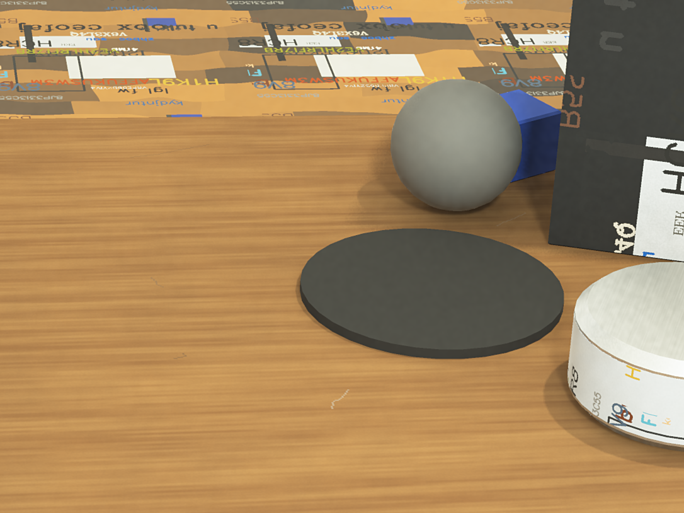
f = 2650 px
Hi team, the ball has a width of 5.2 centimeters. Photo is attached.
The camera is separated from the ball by 103.8 centimeters.
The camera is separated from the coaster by 99.5 centimeters.
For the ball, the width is 5.2 centimeters.
